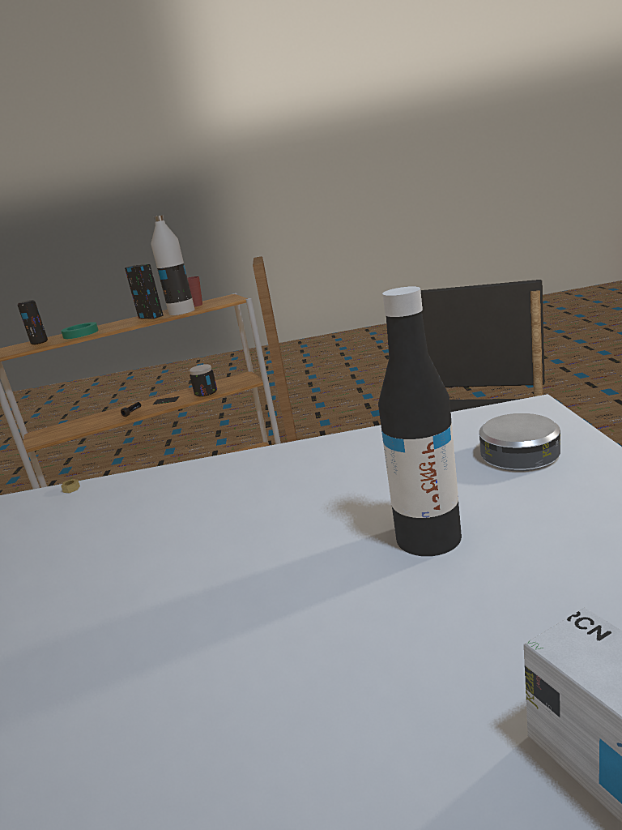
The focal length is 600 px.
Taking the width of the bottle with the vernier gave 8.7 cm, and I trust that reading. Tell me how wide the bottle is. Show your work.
Real size = 8.7 cm, as given
No estimate is needed, so the answer is 8.7 cm.
